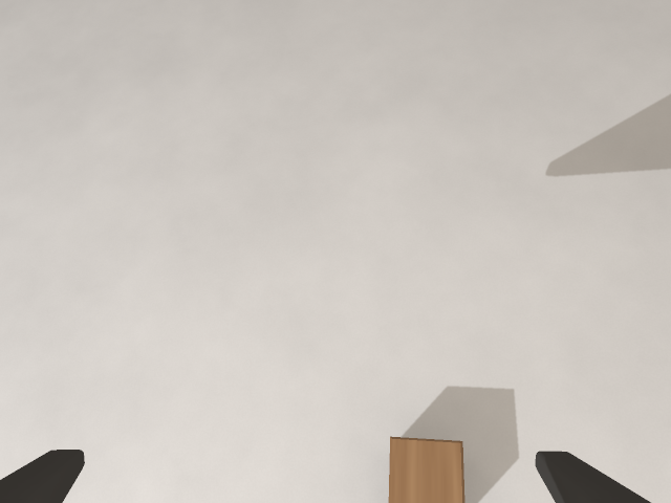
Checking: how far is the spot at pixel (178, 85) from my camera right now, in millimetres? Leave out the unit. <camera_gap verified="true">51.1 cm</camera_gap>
511

